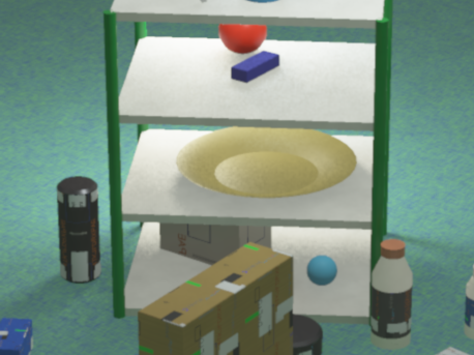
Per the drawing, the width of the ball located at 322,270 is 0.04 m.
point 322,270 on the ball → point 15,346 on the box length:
0.44 m.
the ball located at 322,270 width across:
0.04 m.
